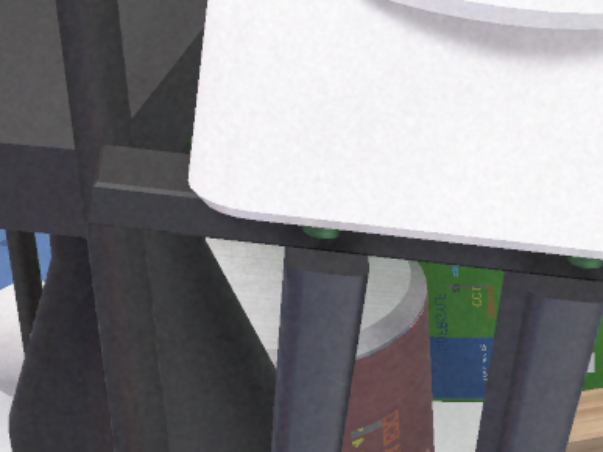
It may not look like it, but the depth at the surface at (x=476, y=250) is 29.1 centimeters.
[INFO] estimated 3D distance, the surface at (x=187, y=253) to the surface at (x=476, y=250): 17.4 centimeters
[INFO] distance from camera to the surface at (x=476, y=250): 29.1 centimeters
